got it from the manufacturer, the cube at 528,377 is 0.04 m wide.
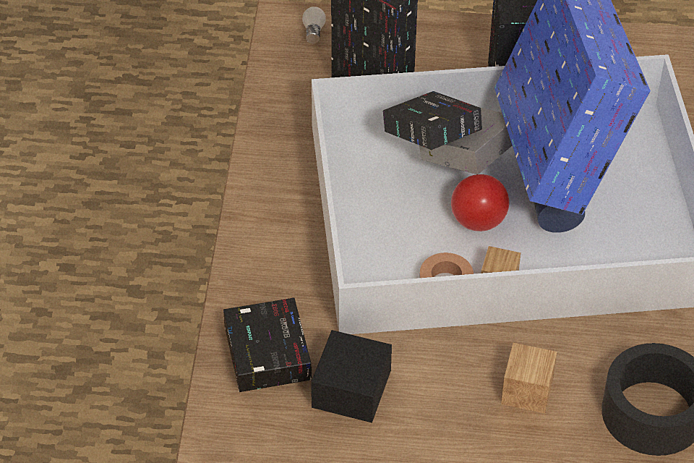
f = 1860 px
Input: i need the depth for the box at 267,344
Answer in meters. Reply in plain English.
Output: The scene depth at the box at 267,344 is 1.63 m.
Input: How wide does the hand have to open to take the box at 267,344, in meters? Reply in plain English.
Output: The width across the box at 267,344 works out to 0.07 m.
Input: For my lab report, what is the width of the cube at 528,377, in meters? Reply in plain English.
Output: In reality, the cube at 528,377 is 0.04 m wide.
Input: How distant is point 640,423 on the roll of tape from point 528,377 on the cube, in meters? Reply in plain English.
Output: The straight-line distance between point 528,377 on the cube and point 640,423 on the roll of tape is 0.1 m.
